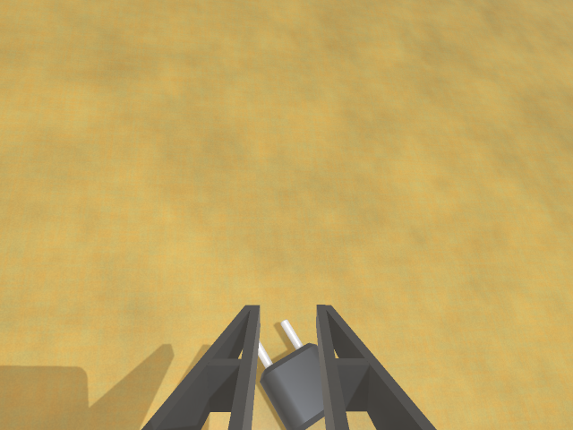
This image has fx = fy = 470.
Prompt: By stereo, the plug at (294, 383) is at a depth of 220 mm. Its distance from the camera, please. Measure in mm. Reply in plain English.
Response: That's 220 mm.

